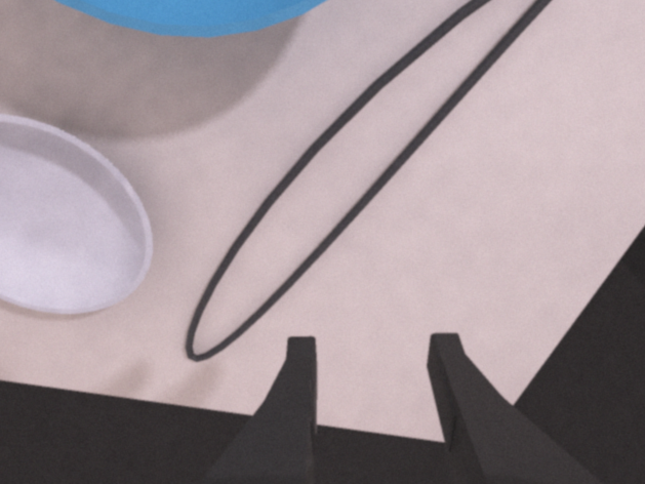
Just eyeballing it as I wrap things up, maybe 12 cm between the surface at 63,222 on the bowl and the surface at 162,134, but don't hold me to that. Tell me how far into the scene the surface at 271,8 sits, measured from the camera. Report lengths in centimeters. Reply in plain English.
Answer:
Measured from the camera, the surface at 271,8 is 13.5 cm away.
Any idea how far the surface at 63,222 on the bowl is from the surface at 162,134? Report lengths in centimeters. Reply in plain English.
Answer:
Between the surface at 63,222 on the bowl and the surface at 162,134, the distance is 7 cm.
